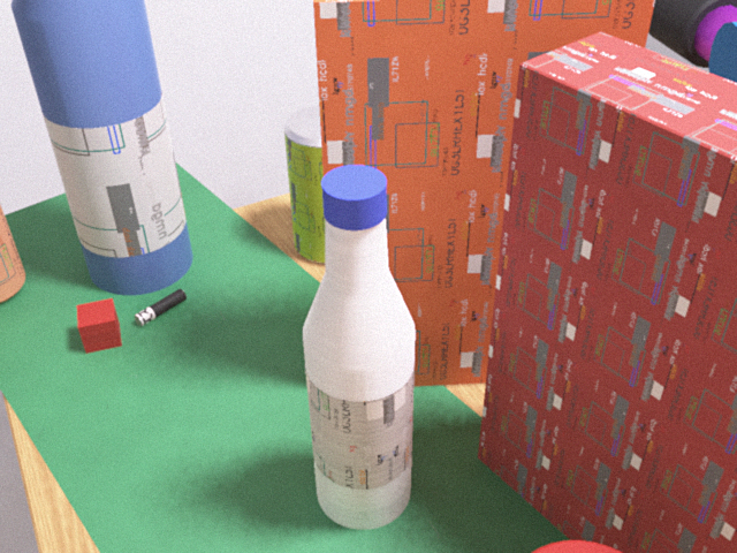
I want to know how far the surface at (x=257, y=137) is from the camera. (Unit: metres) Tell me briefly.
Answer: Roughly 1.124 meters from the viewpoint.
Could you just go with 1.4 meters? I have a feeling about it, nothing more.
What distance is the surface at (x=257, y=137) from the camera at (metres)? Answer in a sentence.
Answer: Its depth is about 1.124 meters.
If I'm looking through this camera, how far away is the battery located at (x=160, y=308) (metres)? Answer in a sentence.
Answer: That's 0.652 meters.
